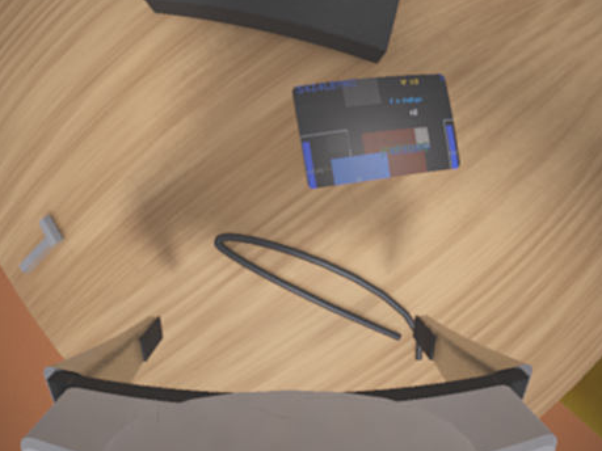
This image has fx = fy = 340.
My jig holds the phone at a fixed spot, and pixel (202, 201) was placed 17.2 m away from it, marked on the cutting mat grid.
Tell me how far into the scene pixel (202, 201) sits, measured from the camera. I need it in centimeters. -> 17.2 m can't be right. It looks like about 17.2cm.
